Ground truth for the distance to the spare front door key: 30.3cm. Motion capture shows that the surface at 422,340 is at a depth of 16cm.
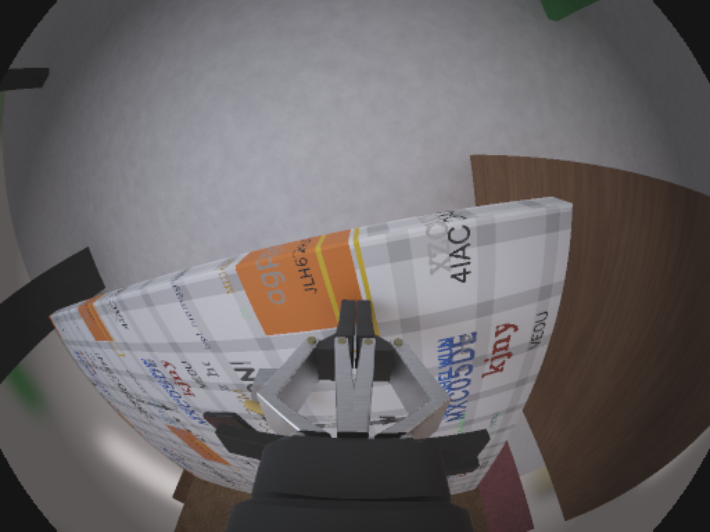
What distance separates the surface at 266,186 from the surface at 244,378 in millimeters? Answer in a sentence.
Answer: I get 684 millimetres.
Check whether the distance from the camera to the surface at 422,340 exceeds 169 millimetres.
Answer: No.
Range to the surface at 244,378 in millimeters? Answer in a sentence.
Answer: The depth is 188 millimetres.
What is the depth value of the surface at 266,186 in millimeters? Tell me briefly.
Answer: Depth: 741 millimetres.
